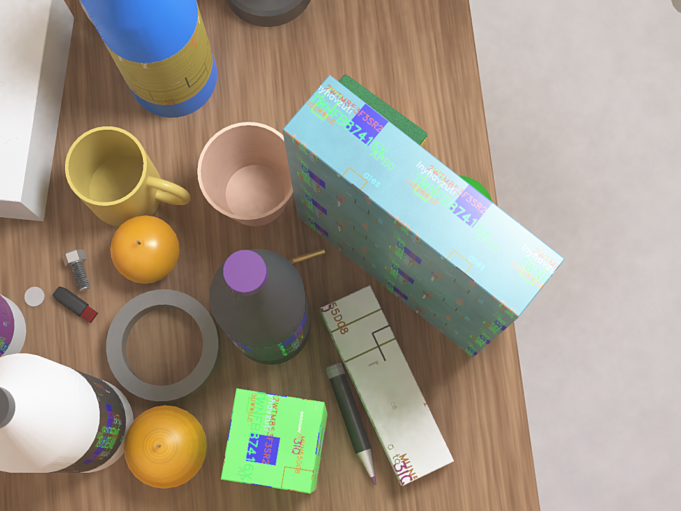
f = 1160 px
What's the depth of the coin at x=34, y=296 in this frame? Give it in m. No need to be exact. It's roughly 1.11 m from the lens.
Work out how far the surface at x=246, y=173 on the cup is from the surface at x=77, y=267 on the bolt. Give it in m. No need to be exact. Around 0.19 m.
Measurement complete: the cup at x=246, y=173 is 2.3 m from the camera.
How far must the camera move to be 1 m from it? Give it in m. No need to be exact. That would be 1.3 m.
